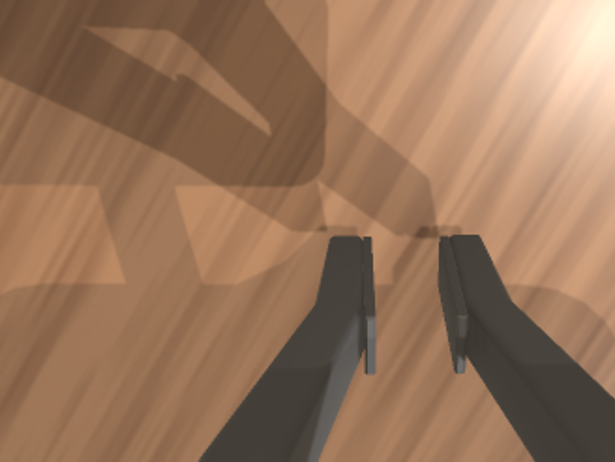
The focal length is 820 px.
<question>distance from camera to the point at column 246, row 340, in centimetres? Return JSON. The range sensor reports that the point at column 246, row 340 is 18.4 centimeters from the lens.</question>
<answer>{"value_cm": 18.4}</answer>
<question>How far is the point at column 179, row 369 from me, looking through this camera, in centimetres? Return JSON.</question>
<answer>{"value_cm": 18.7}</answer>
